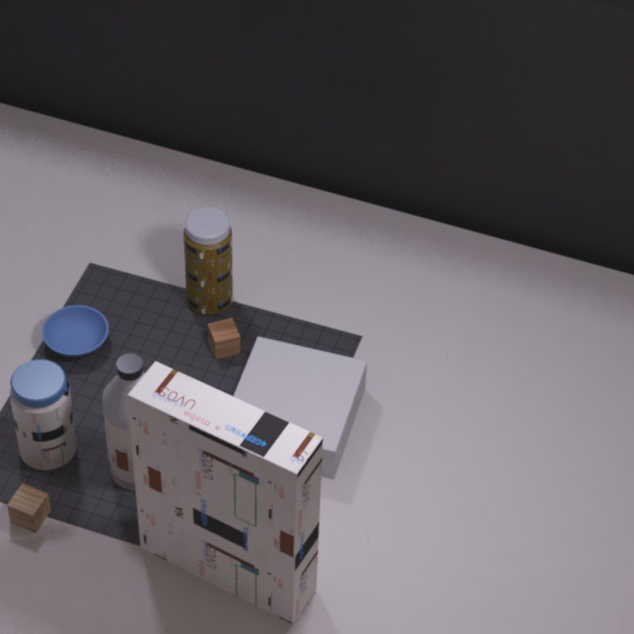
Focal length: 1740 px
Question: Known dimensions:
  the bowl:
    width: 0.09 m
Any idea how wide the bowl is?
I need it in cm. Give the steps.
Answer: Real size ≈ 9.0 cm (your figure)
Answer: 9.0 cm
